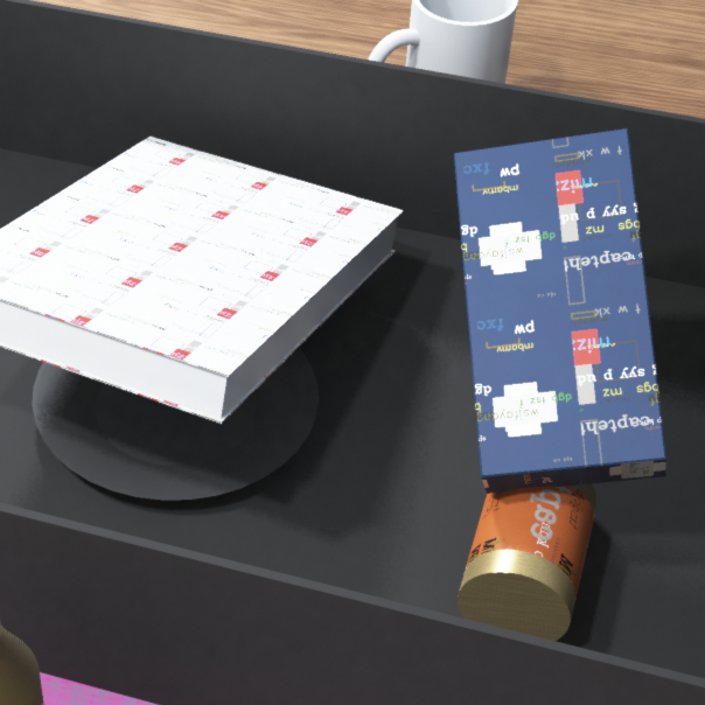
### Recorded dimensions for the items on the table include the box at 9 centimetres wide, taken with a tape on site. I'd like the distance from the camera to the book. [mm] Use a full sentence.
Along the camera's viewing axis, the book is 909 mm out.

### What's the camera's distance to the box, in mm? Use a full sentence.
The range from the camera to the box is 863 mm.

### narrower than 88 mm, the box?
No

